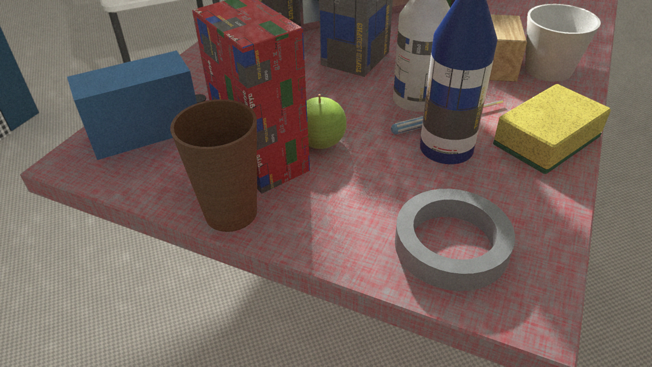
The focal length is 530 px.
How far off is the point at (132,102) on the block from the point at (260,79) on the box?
About 7.5 inches.
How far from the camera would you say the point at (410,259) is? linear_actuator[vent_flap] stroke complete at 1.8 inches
Somewhere near 18.6 inches.
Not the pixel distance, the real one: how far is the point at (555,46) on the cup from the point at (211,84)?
Close to 17.3 inches.
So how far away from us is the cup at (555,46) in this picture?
The depth is 26.8 inches.
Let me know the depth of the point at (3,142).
81.2 inches, roughly.
